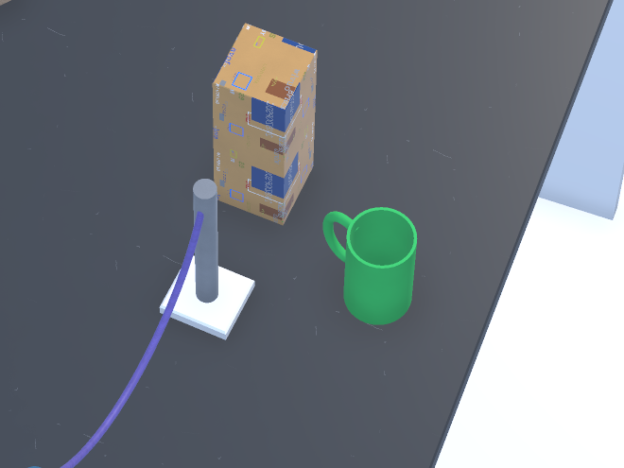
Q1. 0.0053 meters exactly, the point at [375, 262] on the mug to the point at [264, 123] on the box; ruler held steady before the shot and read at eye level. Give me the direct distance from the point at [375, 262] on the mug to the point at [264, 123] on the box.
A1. Roughly 0.2 meters. The 0.0053 meters figure must have the wrong number or unit.

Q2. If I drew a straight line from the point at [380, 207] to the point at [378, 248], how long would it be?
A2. approx. 0.07 meters

